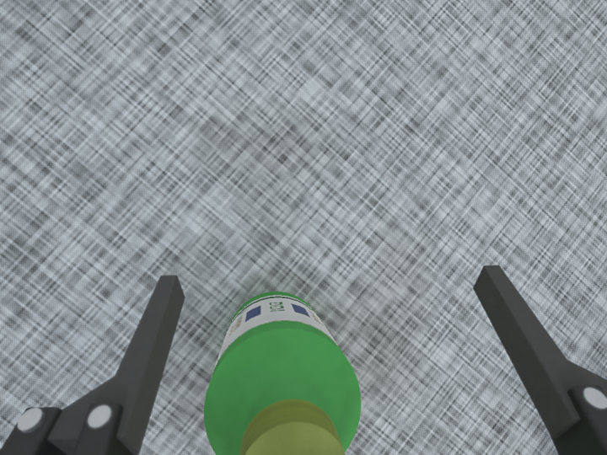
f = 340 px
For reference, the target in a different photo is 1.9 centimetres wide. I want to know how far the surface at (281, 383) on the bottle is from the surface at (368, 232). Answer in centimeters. 13.3 centimetres
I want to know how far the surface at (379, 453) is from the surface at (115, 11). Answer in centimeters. 32.2 centimetres
